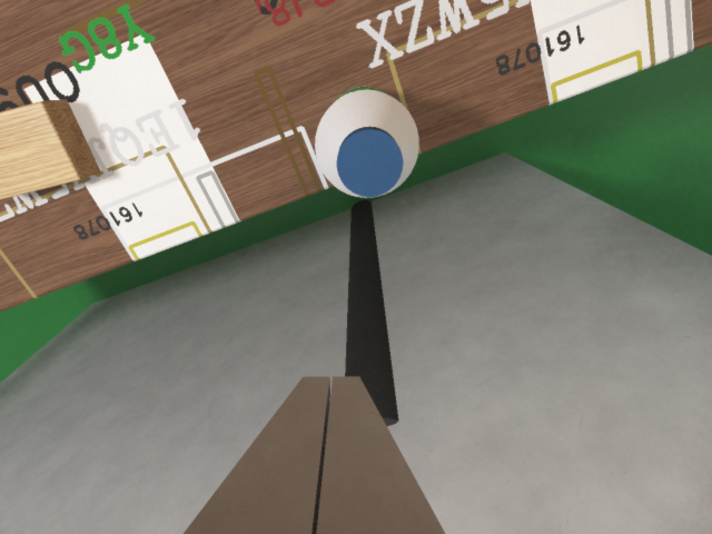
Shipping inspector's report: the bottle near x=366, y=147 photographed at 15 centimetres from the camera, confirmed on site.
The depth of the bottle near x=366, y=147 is 15 centimetres.
